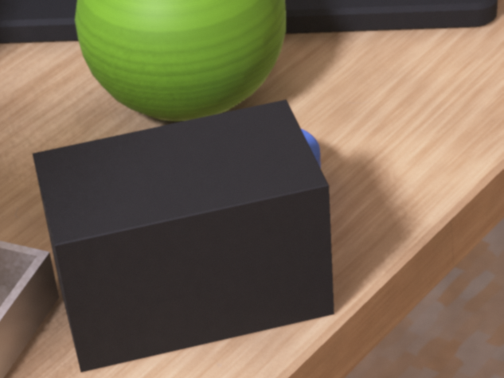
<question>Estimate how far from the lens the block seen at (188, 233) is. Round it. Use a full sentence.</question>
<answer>Measured from the camera, the block seen at (188, 233) is 0.46 m away.</answer>
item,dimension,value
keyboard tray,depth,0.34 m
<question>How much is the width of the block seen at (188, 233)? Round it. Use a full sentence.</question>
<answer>In reality, the block seen at (188, 233) is 0.09 m wide.</answer>
